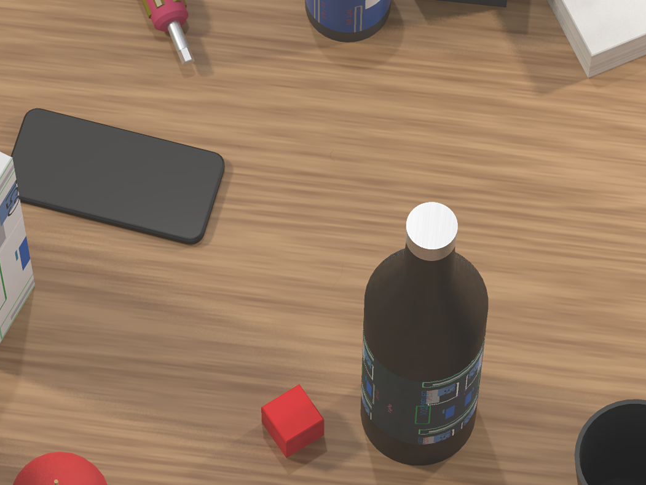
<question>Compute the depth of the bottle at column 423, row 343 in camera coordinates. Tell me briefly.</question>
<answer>Estimated at 2.22 m.</answer>
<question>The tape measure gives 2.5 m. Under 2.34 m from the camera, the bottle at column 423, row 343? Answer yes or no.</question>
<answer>no</answer>
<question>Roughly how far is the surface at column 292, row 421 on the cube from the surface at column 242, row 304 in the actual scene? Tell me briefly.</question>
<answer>Straight line: 0.12 m.</answer>
